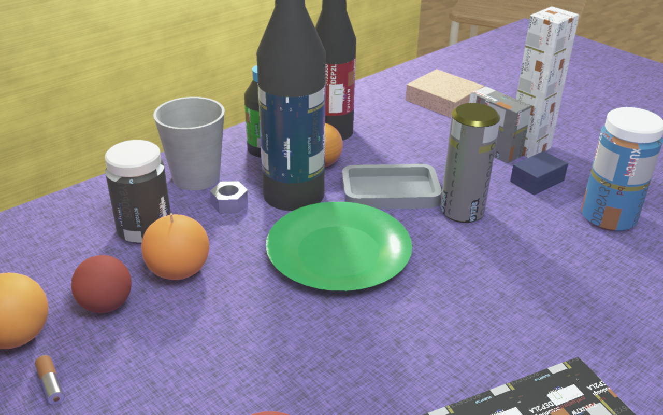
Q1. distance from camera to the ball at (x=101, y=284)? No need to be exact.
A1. The camera is separated from the ball at (x=101, y=284) by 68 centimetres.

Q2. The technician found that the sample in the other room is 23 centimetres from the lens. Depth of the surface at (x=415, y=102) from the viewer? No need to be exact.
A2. Along the camera's viewing axis, the surface at (x=415, y=102) is 110 centimetres out.

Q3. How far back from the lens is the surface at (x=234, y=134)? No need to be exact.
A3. Relative to the camera, the surface at (x=234, y=134) sits at a depth of 102 centimetres.

